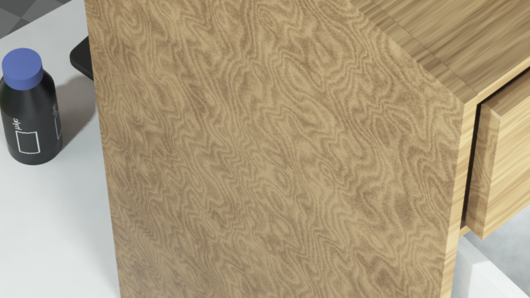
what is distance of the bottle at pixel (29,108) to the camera 1.51 m.
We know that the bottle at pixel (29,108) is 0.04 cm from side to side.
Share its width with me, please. About 0.04 m, going by the photo. Is 0.04 cm a typo?
